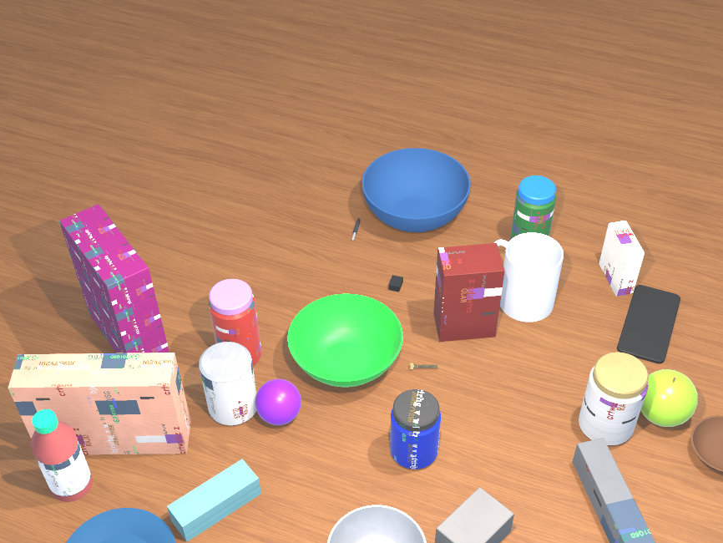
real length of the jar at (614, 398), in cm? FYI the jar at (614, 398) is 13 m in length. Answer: 13 m can't be right. It looks like about 13 cm.
